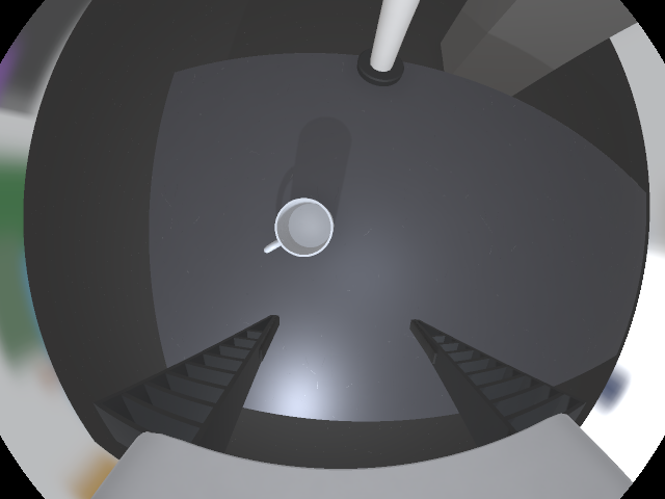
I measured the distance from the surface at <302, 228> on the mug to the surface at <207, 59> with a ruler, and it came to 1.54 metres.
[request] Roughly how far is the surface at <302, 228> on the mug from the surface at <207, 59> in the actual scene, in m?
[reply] 1.54 metres
